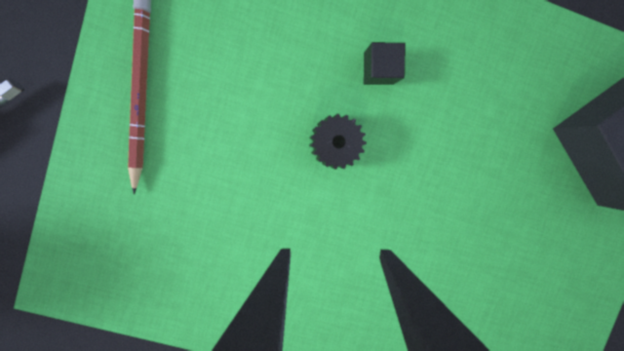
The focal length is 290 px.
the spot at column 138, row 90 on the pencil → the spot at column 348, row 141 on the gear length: 14 centimetres
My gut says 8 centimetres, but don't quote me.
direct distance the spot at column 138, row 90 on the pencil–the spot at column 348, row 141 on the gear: 14 centimetres
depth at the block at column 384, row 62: 18 centimetres
